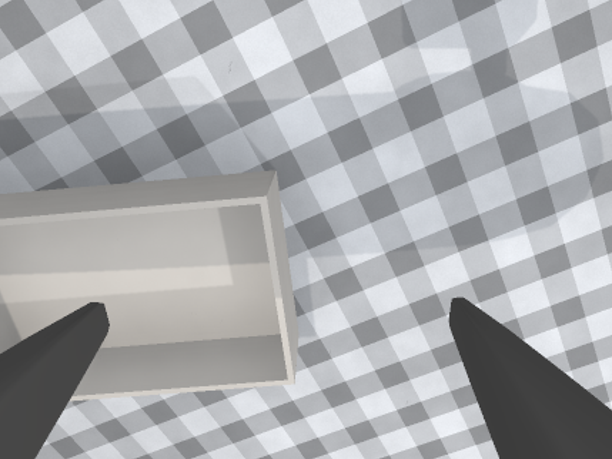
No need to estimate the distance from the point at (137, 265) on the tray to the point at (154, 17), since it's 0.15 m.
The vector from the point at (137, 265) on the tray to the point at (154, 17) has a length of 0.15 m.
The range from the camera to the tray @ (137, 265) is 0.259 m.
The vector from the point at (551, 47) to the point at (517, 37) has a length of 0.02 m.
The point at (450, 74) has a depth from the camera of 0.202 m.
